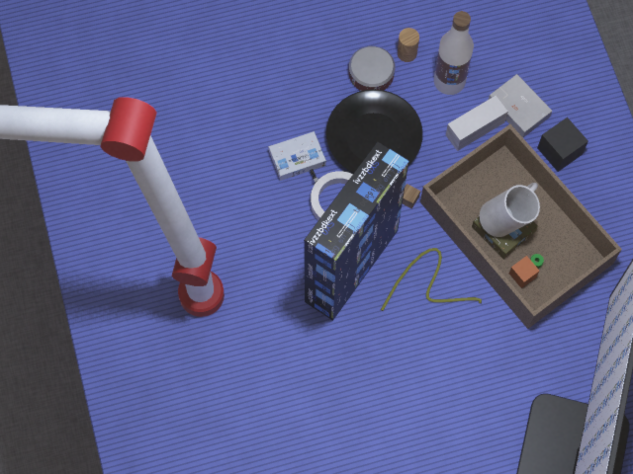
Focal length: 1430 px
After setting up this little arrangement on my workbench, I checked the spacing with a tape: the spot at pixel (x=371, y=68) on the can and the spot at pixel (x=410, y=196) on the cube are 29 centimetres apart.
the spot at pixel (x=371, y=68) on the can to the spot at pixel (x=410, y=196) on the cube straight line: 29 centimetres.
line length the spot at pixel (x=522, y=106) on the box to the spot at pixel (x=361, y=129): 33 centimetres.
